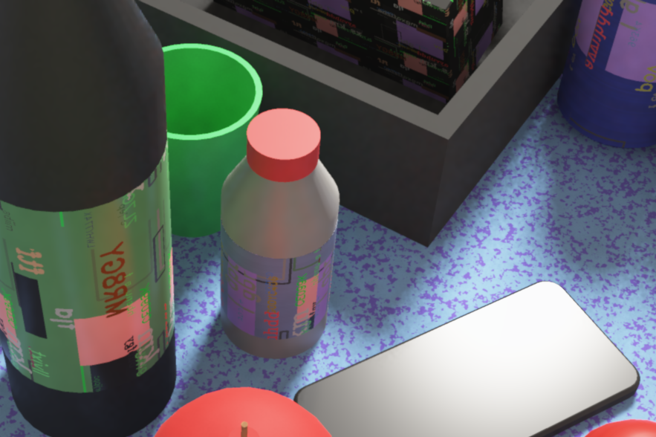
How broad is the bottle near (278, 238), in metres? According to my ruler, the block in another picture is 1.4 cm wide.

0.05 meters

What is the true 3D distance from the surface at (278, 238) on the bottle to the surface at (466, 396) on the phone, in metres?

0.118 meters

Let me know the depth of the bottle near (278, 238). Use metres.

0.529 meters

